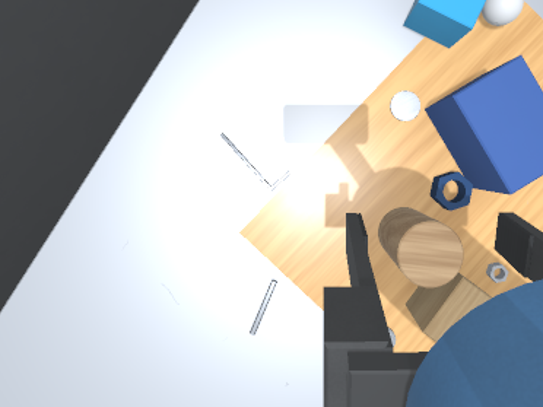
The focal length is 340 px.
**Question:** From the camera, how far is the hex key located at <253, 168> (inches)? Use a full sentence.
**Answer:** Relative to the camera, the hex key located at <253, 168> sits at a depth of 10 inches.

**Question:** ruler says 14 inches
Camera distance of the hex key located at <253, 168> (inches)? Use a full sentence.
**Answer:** The hex key located at <253, 168> sits 14 inches from the camera.

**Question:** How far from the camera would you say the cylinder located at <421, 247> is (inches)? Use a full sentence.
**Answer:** The depth of the cylinder located at <421, 247> is 10 inches.

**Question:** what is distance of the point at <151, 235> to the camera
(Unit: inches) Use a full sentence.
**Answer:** The camera sees the point at <151, 235> at a depth of 15 inches.

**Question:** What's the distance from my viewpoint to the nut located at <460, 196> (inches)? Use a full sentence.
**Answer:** Seen from the camera, the nut located at <460, 196> lies at a depth of 13 inches.

